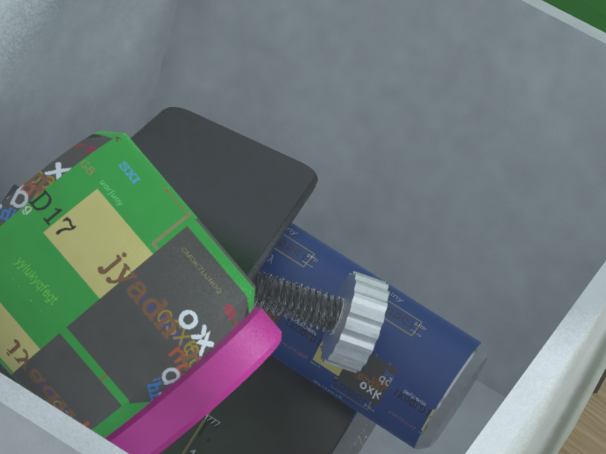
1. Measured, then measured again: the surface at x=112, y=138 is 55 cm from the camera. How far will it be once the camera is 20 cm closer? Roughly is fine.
35 cm
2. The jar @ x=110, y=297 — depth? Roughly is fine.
53 cm
